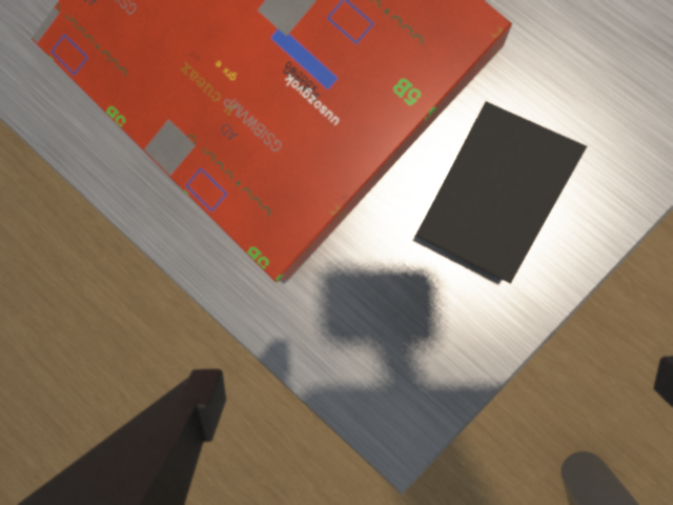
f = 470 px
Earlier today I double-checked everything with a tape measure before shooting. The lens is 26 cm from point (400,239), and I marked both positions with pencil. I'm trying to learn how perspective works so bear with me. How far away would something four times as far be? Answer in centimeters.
104 cm
